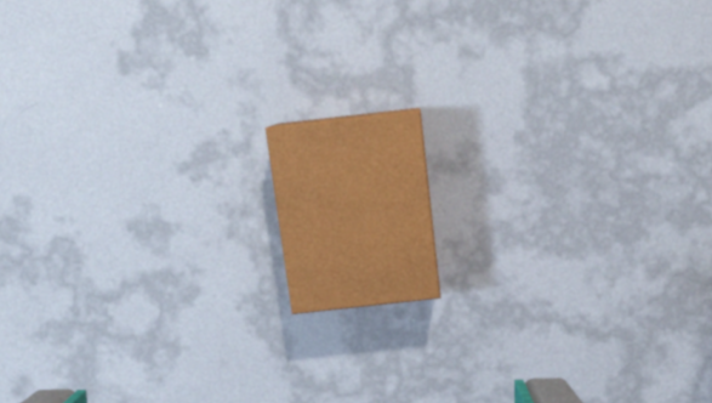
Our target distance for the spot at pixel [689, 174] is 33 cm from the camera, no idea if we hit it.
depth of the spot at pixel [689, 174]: 29.1 cm
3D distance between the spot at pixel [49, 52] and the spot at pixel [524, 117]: 18.2 cm
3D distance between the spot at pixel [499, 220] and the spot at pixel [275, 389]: 11.4 cm
